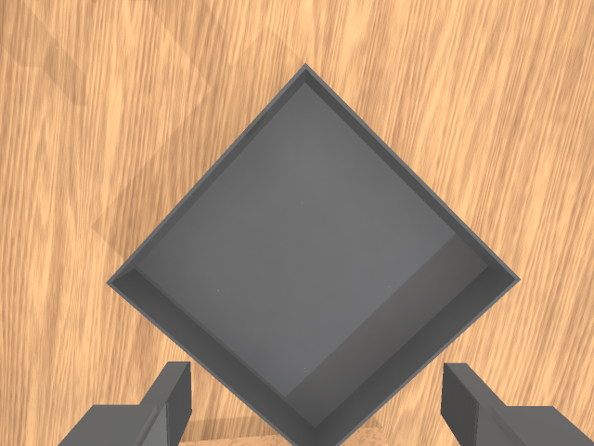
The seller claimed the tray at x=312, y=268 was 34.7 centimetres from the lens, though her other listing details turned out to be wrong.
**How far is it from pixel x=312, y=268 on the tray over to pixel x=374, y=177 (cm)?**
8.1 centimetres

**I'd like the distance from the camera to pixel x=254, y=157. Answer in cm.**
26 centimetres

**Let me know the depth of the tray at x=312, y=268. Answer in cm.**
27.2 centimetres

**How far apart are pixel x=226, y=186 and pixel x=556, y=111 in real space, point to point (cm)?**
23.9 centimetres

